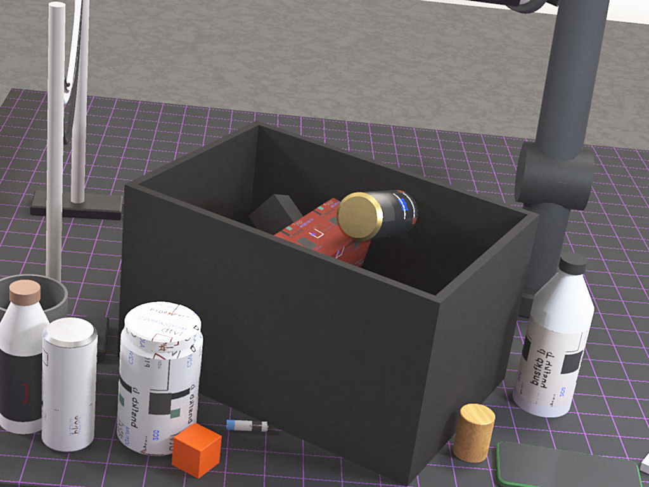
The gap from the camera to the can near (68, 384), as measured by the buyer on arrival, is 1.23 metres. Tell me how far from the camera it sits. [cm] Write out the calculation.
Depth = 123.0 cm (your figure)
Answer: 123.0 cm
